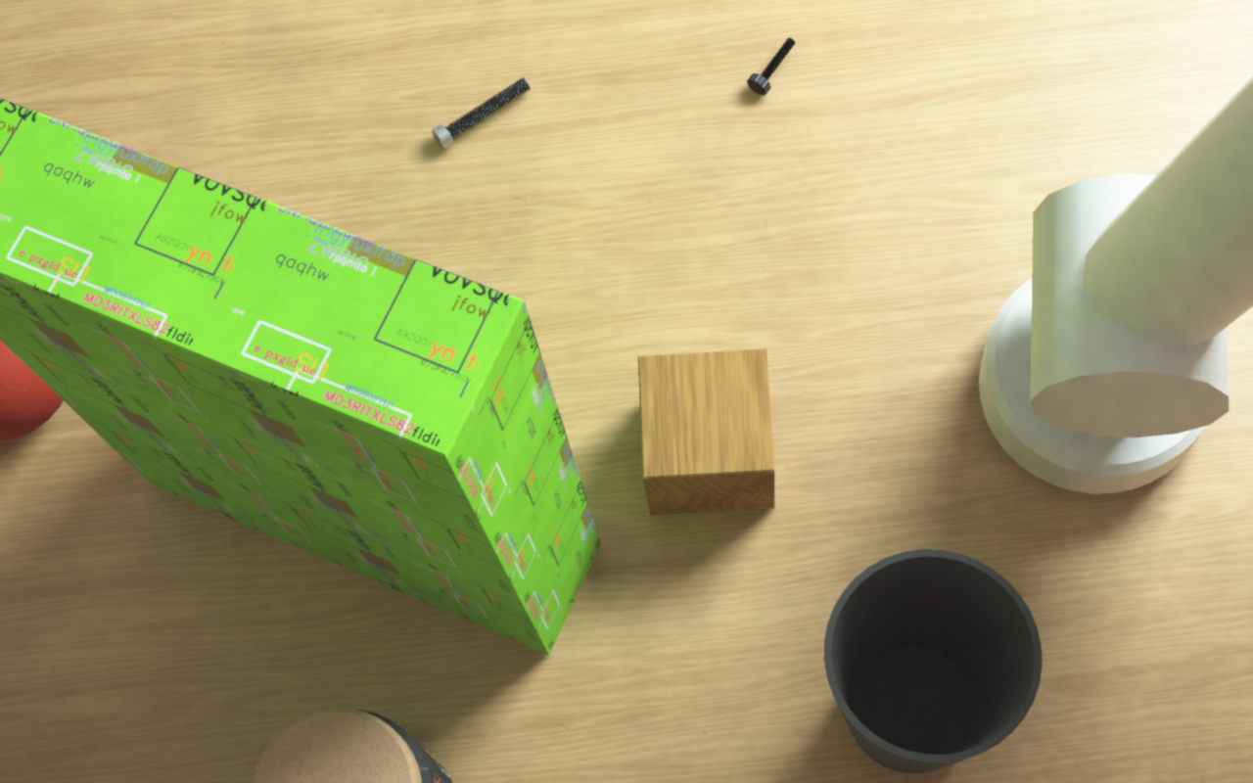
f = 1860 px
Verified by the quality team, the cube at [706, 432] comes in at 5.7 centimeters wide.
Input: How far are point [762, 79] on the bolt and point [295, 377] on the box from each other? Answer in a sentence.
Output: Measured point to point, point [762, 79] on the bolt and point [295, 377] on the box are 40.9 centimeters apart.
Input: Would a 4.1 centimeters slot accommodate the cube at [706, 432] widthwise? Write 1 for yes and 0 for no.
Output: 0
